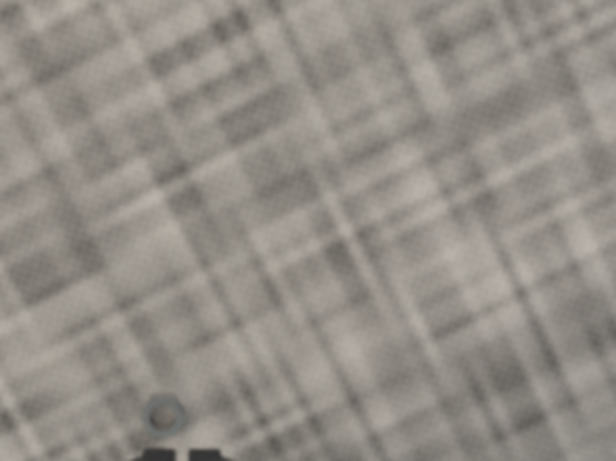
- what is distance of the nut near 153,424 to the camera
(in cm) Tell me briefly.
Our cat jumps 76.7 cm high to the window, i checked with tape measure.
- The camera sees the nut near 153,424 at a depth of 21.2 cm.
